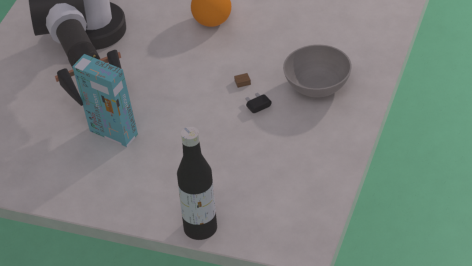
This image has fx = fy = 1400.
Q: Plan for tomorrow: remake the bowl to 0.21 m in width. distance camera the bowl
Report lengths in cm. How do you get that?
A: Real size ≈ 13.0 cm
Endpoints: (283, 71), (350, 71)
Size in pixels = 350 - 283 = 67 px
Distance from the camera = focal length * real size / size in pixels = 1400 * 13.0 / 67 = 271.6 cm
